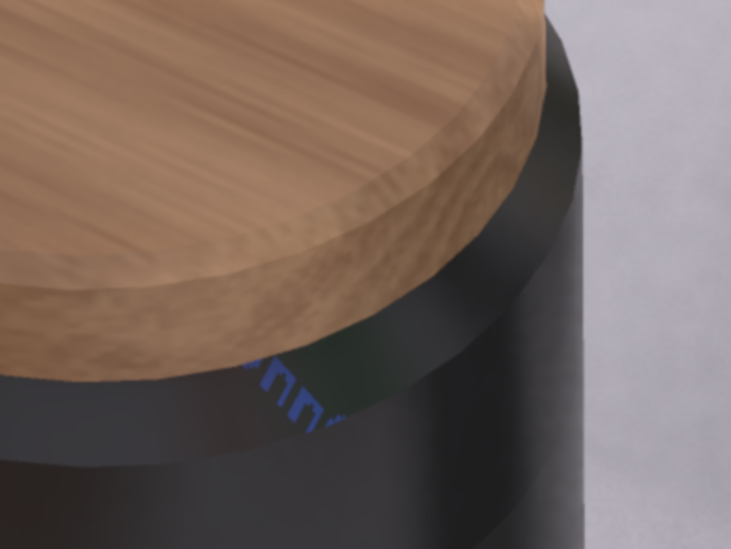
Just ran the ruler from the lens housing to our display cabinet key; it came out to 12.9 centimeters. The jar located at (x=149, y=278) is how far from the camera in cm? Somewhere near 38 centimeters.
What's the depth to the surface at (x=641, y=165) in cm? About 60 centimeters from the camera.
